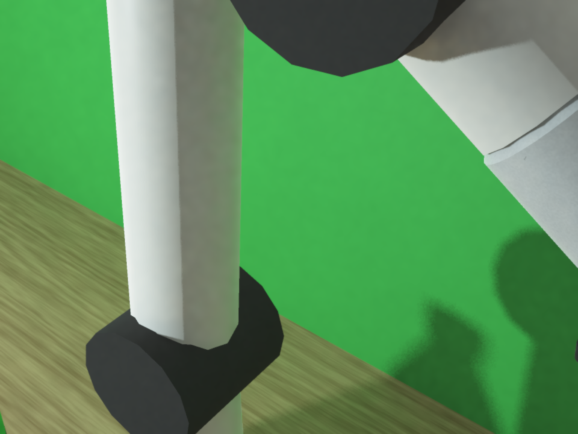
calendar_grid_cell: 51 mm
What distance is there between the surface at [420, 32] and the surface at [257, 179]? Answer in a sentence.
My estimate is 539 mm.
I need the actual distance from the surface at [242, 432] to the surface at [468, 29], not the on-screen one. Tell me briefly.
Around 335 mm, point to point.
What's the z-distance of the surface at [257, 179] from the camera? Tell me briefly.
738 mm.
